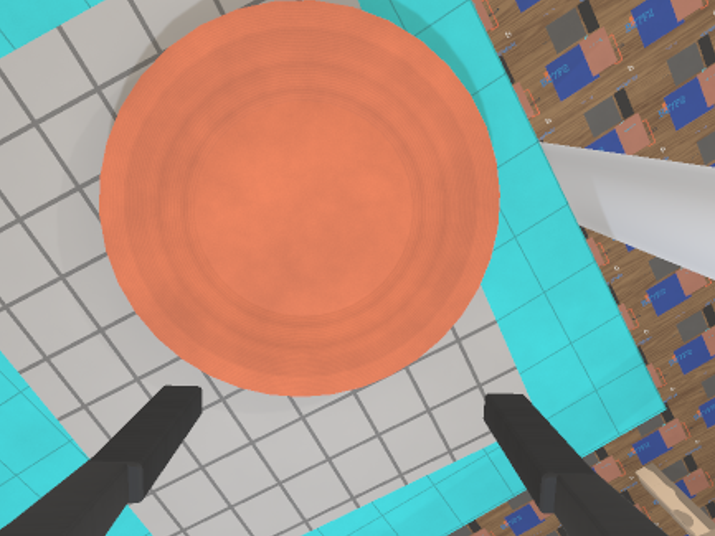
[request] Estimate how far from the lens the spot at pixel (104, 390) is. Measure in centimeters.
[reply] 35.7 cm.
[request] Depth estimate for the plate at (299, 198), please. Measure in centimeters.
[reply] 33.4 cm.
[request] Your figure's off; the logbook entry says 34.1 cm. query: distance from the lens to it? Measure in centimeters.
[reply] 34.1 cm.
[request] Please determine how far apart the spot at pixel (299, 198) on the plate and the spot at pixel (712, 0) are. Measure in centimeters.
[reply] 124.1 cm.
